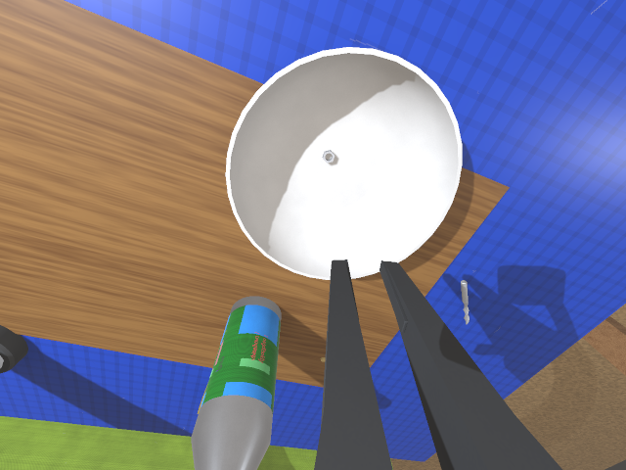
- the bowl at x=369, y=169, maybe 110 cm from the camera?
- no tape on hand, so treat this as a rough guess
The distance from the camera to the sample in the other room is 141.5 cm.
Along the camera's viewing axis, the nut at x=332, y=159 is 23 cm out.
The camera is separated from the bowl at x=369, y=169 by 24.1 cm.
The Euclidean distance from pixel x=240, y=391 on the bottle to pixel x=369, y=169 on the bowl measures 22.8 cm.
